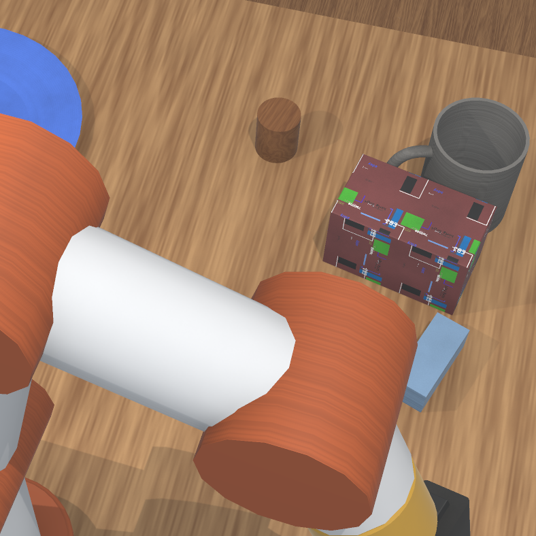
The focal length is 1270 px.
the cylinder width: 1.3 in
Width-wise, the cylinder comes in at 1.3 in.
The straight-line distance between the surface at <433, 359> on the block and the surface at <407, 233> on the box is 3.6 in.
